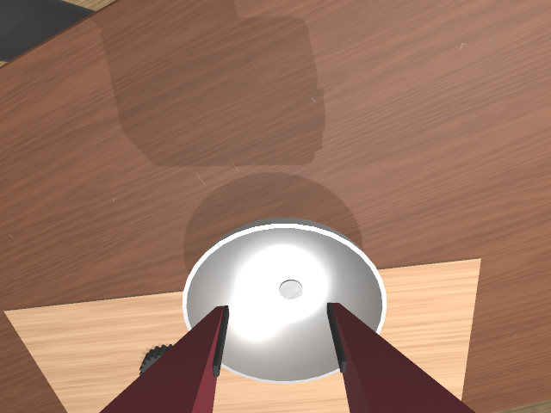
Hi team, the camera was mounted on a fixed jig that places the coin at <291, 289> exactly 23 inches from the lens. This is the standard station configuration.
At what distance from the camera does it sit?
23 inches
